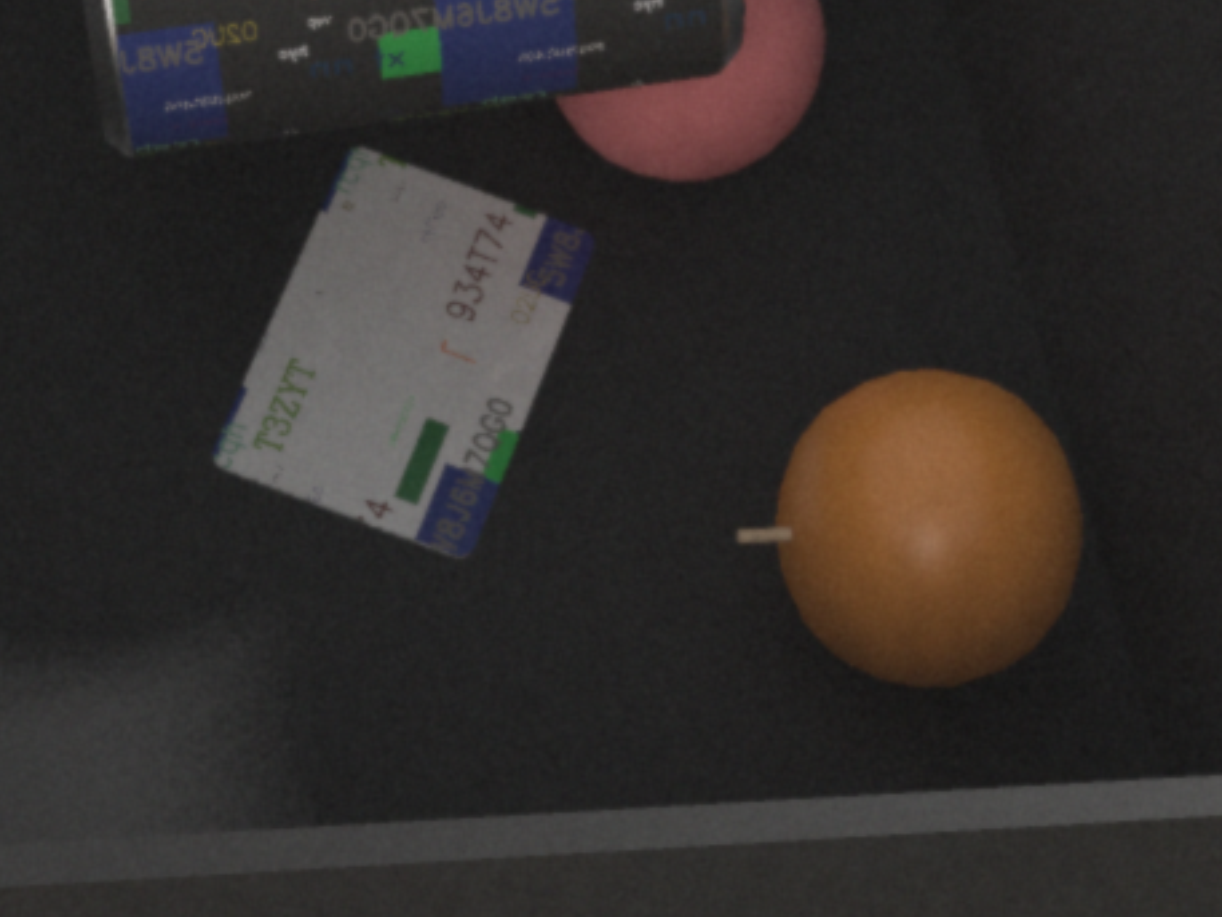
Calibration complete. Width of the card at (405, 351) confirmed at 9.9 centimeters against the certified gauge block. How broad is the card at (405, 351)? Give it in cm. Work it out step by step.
True span = 9.9 cm (from the question)
So the width is 9.9 cm.
